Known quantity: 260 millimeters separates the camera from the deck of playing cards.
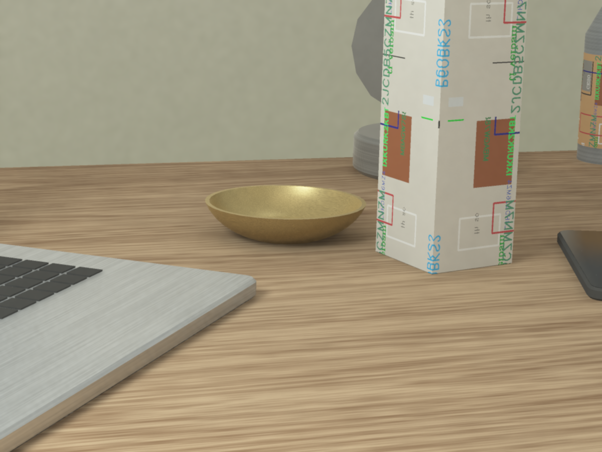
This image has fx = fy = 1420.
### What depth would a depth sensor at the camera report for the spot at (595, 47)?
Relative to the camera, the spot at (595, 47) sits at a depth of 1304 millimeters.

